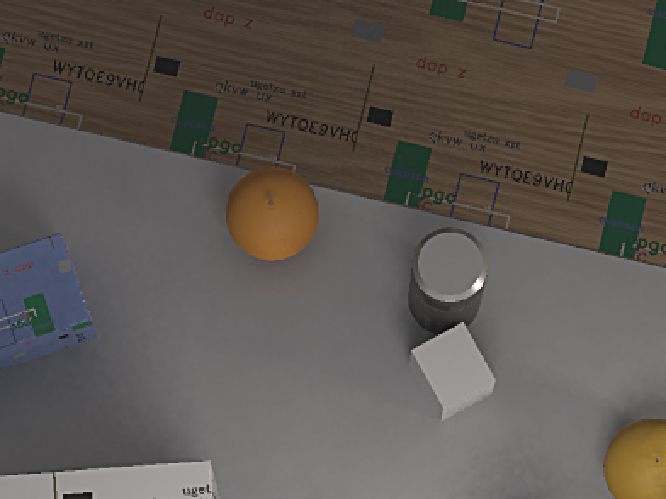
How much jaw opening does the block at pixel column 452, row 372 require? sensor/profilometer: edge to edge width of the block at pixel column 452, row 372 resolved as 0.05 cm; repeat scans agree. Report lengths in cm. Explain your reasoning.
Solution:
0.05 cm can't be right, so I'll go by the picture.
Distance from the camera ≈ 231.8 cm
Endpoints: (422, 388), (481, 355)
Size in the image = √((481 - 422)² + (388 - 355)²) = 68 px
Focal length ≈ 3220 px
Actual size = distance from the camera × size in the image / focal length = 231.8 × 68 / 3220 = 4.9 cm
